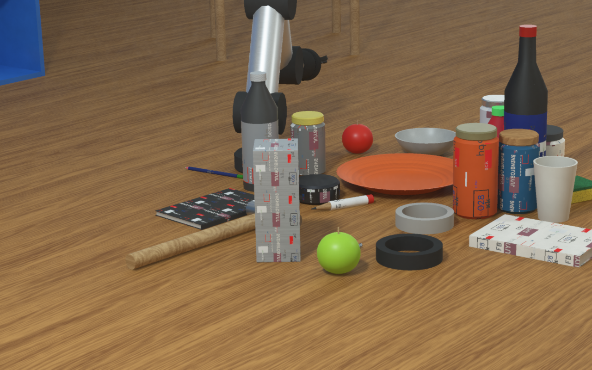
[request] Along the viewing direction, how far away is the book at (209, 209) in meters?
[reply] It's about 2.2m away.
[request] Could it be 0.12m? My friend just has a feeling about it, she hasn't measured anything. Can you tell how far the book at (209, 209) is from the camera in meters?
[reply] Approximately 2.2m.
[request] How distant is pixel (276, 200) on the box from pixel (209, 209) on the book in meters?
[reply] Straight line: 0.29m.
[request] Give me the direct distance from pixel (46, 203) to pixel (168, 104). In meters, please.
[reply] About 0.8m.
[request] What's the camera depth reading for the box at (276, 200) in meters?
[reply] 1.93m.
